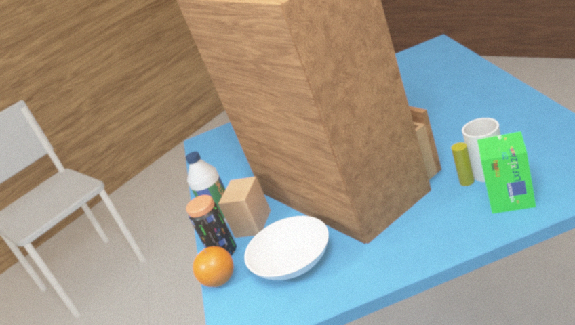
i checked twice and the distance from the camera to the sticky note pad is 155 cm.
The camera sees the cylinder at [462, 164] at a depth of 115.4 cm.
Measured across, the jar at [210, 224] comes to 5.9 cm.
